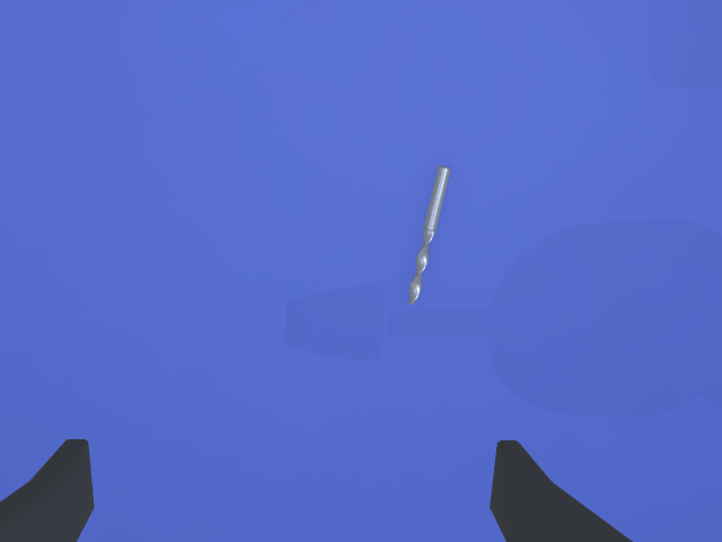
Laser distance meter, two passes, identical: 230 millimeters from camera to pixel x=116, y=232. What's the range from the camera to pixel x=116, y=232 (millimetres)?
230 millimeters

